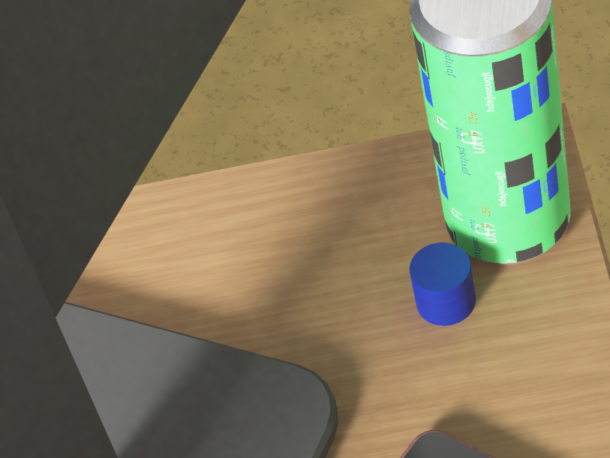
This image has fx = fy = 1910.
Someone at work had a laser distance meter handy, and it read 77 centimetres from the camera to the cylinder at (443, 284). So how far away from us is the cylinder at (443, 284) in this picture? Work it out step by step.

Distance from the camera ≈ 77.0 cm (given)
So the depth is 77.0 cm.
